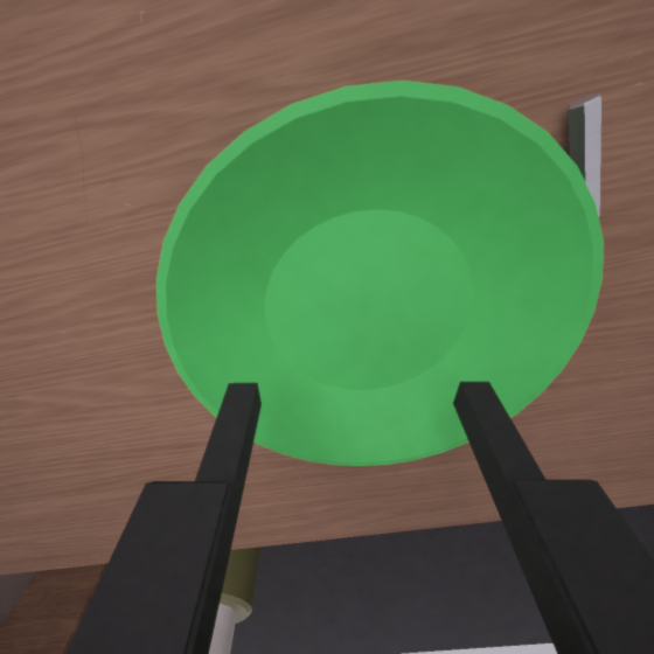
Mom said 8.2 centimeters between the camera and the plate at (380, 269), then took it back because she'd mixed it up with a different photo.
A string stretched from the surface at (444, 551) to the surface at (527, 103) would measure 236.8 centimeters.
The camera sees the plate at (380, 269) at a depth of 12.2 centimeters.
